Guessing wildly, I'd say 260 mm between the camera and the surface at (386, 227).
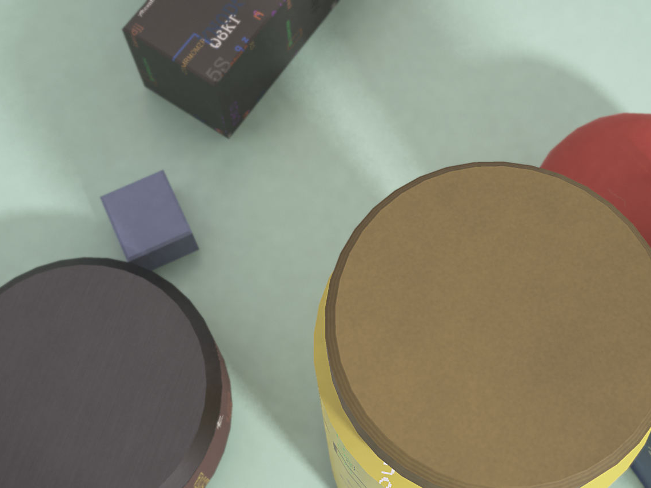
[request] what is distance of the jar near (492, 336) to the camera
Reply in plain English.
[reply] 185 mm.
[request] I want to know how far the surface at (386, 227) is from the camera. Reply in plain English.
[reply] The surface at (386, 227) sits about 193 mm away.
